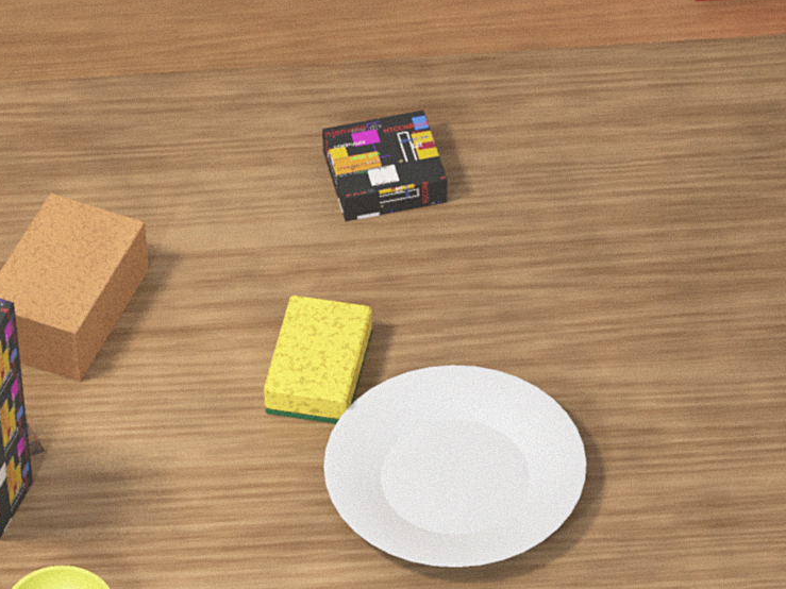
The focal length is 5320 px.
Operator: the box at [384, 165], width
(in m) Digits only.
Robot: 0.09
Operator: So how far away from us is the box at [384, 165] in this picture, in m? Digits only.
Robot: 4.29
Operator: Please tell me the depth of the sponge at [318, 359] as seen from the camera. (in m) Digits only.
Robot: 4.15
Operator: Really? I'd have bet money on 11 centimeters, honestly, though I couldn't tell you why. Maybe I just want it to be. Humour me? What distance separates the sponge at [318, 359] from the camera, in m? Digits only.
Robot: 4.15
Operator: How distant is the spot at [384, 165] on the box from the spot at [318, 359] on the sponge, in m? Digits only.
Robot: 0.21
